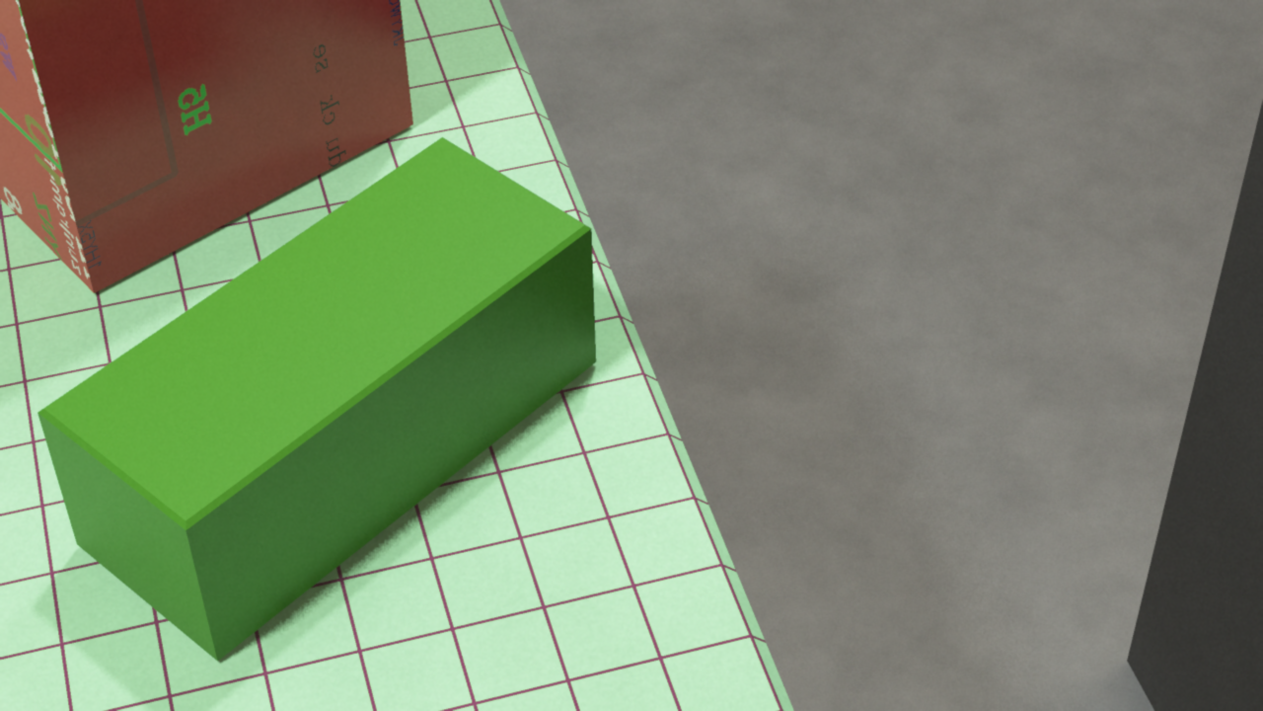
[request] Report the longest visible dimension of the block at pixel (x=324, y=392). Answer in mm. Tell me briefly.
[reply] Around 78 mm, longest side.
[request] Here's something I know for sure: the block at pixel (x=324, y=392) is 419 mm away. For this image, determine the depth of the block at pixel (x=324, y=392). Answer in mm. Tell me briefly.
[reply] It's 419 mm, as stated.
